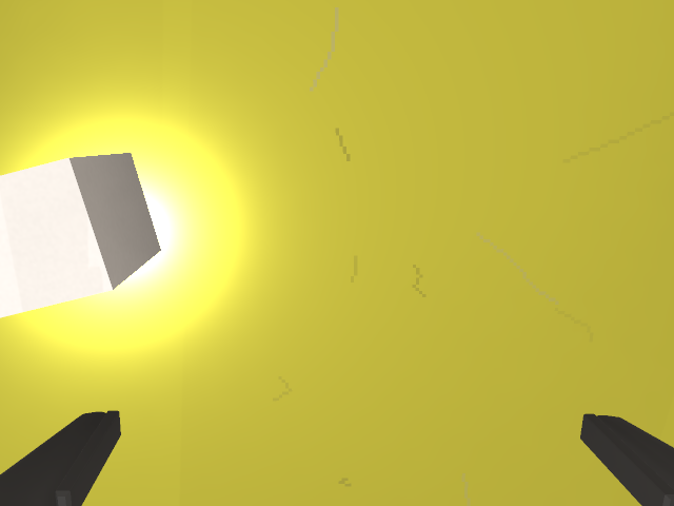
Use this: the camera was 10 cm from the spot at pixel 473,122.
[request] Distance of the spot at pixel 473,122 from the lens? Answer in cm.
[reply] 10 centimetres.
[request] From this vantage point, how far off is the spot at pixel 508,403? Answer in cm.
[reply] ~11.2 centimetres.
